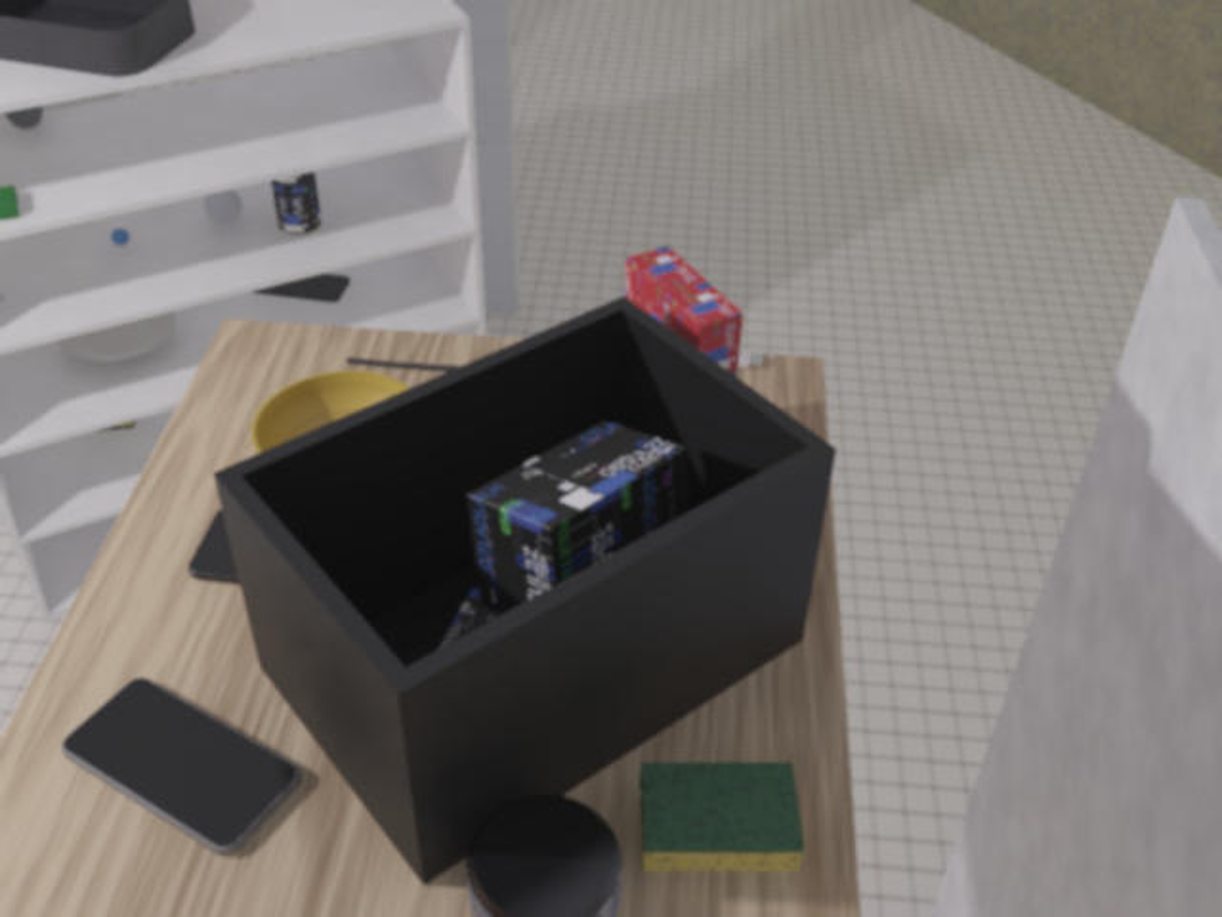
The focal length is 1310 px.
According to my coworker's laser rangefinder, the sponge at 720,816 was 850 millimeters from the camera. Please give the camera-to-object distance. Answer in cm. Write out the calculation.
Distance = 85.0 cm (given)
Answer: 85.0 cm
